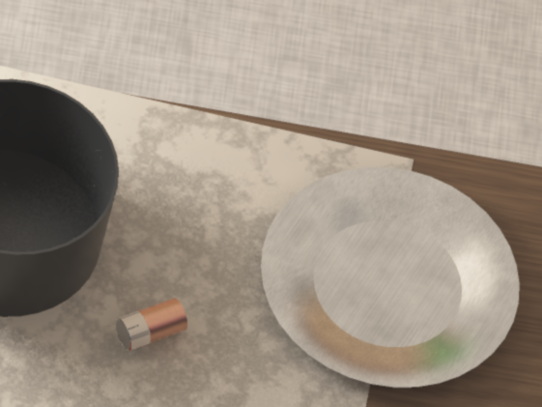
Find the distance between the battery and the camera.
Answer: 14.6 feet.
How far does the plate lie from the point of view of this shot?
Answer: 14.8 feet.
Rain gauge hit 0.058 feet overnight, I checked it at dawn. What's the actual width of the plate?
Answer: 0.8 feet.
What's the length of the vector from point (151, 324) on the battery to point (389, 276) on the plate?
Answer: 0.8 feet.
